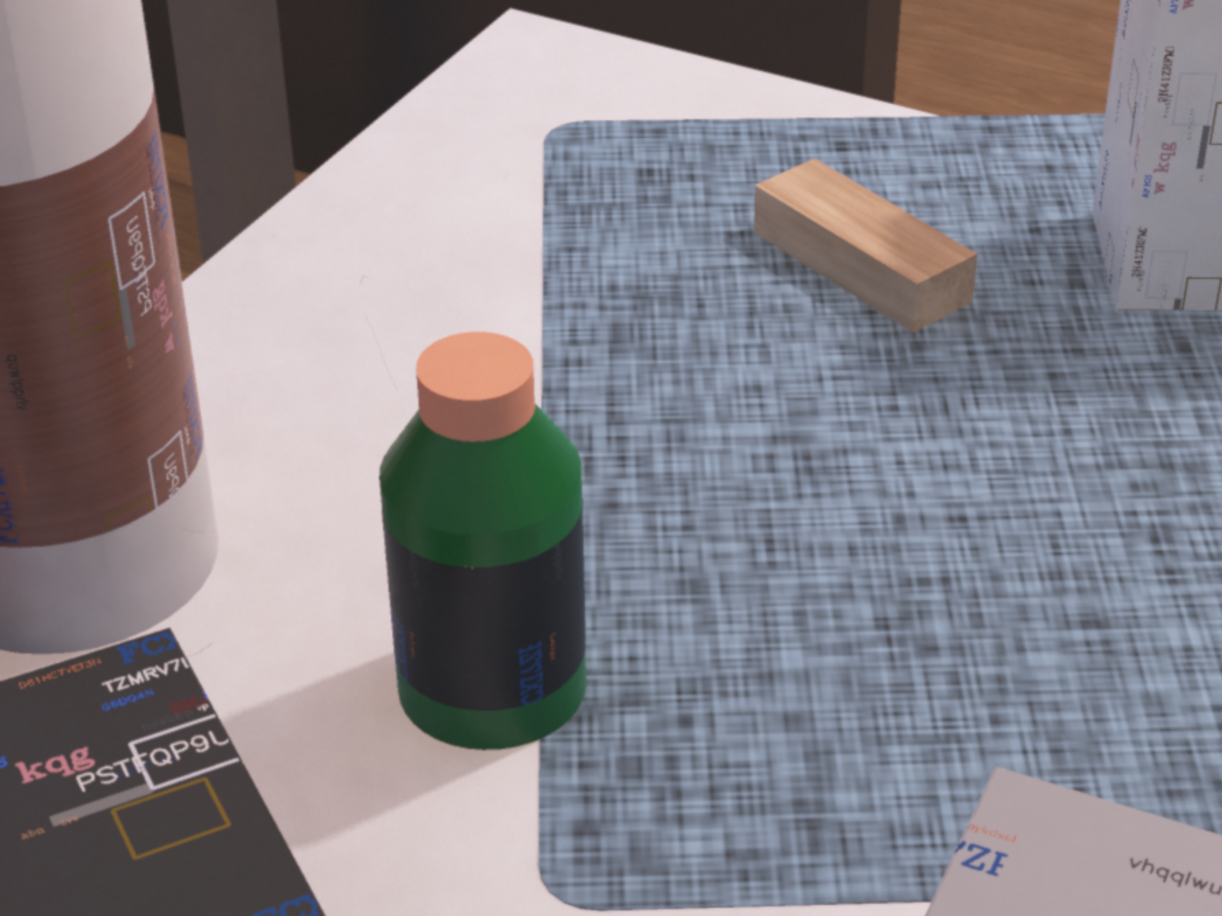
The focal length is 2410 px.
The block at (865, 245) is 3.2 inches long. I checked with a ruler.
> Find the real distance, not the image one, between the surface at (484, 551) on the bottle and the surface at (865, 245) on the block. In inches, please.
9.4 inches
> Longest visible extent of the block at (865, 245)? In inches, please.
3.2 inches
